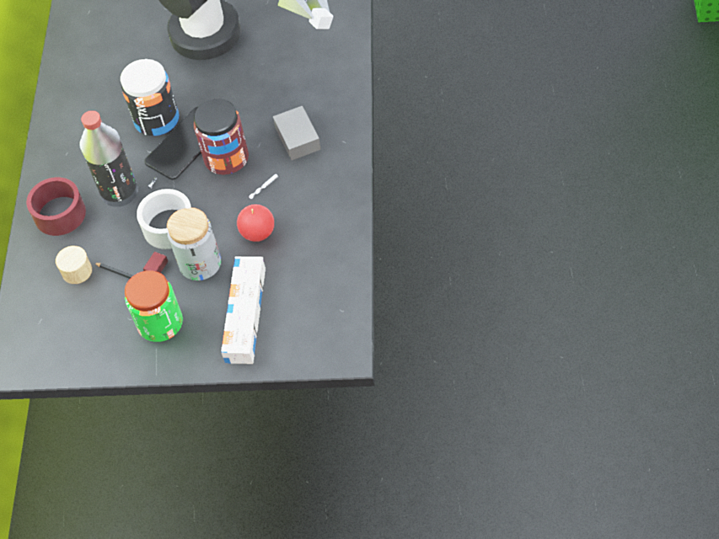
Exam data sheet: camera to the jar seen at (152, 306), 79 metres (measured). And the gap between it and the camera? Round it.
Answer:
It looks closer to 2.1 metres, so I'd double-check that 79 metres.
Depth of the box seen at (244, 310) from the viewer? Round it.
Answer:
Around 2.1 metres.
